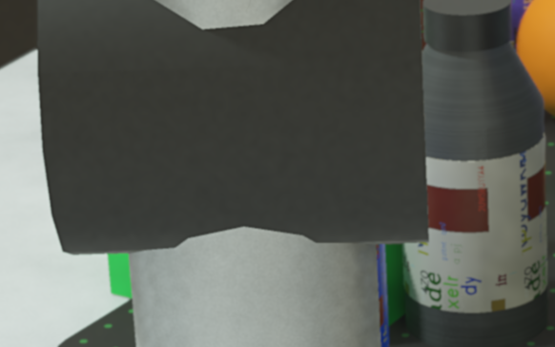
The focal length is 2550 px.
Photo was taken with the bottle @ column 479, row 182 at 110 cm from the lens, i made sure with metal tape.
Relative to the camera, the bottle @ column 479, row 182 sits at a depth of 110 cm.
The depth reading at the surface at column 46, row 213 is 131.1 cm.
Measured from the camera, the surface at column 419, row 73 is 80.9 cm away.
